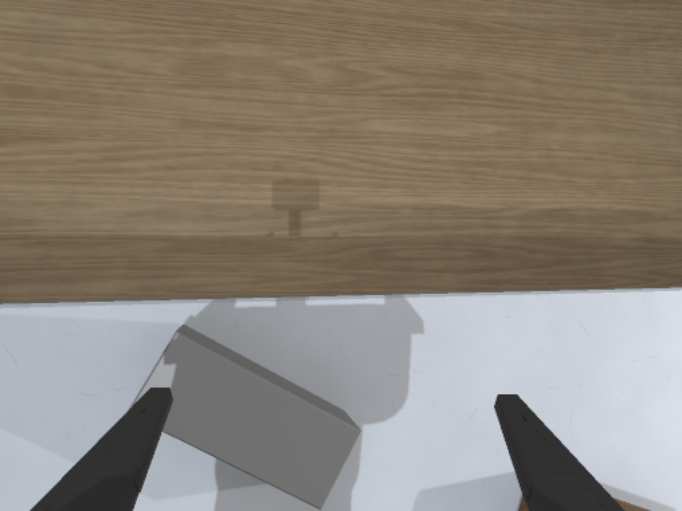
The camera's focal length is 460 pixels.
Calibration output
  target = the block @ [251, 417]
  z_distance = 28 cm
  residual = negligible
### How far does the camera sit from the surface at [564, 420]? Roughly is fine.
39 cm

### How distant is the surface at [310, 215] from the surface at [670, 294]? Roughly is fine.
102 cm

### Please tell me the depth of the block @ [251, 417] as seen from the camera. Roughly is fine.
28 cm

